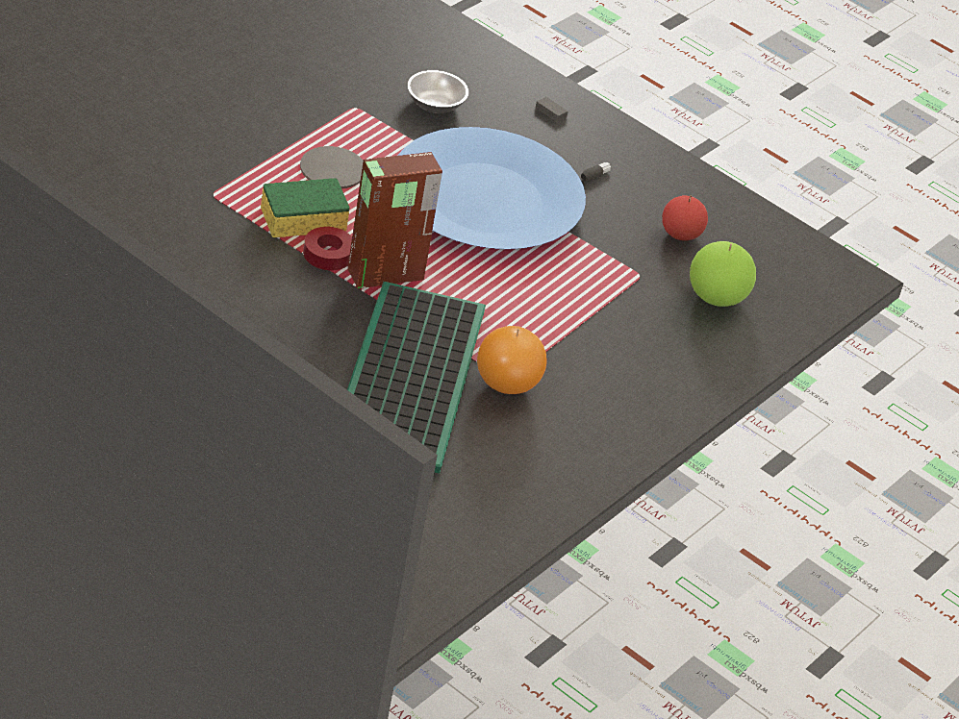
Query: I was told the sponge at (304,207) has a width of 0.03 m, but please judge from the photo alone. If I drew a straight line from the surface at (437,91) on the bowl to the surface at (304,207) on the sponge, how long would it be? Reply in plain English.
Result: It's about 0.38 m.
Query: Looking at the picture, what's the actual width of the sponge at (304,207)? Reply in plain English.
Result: Somewhere near 0.07 m.
